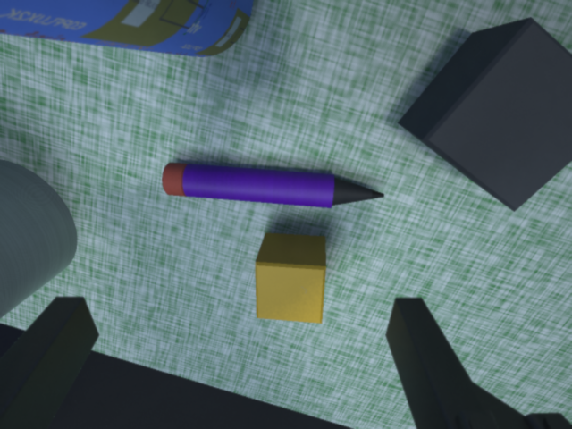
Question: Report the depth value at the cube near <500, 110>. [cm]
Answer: About 11.7 cm

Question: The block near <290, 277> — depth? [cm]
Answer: About 16.8 cm

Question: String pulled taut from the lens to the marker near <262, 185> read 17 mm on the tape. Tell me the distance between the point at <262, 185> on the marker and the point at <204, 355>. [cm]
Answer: About 14.8 cm

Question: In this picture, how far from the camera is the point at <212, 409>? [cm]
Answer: About 58.4 cm

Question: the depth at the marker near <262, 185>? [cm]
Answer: It looks closer to 17 cm, so I'd double-check that 17 mm.

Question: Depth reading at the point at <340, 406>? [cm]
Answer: About 25.2 cm

